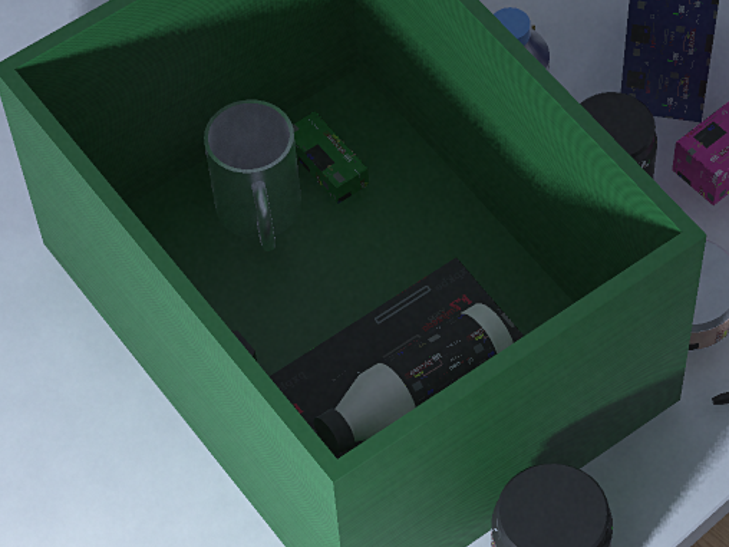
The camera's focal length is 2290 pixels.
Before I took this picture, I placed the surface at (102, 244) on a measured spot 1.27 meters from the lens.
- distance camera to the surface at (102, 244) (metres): 1.27
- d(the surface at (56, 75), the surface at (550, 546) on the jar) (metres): 0.38
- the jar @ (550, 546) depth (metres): 1.19
